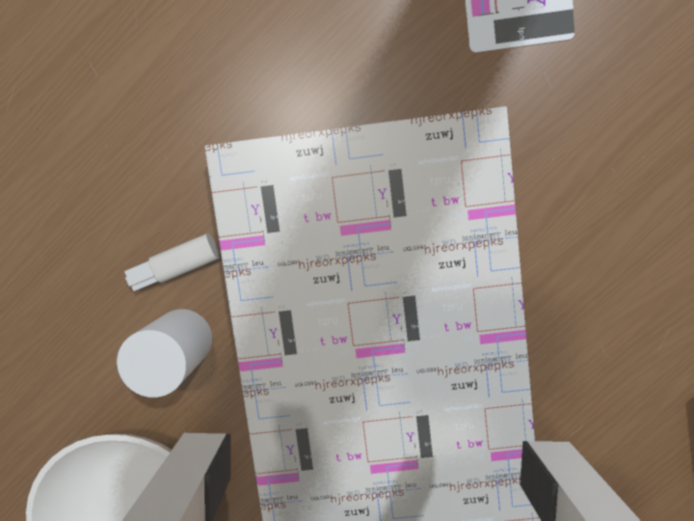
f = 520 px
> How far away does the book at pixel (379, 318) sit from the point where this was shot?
Approximately 26.6 centimetres.
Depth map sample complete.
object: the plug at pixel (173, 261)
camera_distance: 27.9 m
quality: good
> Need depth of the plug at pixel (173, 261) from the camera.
That 27.9 m doesn't fit this picture. I'd estimate 27.9 centimetres.
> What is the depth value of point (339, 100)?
Point (339, 100) sits about 27.8 centimetres away.
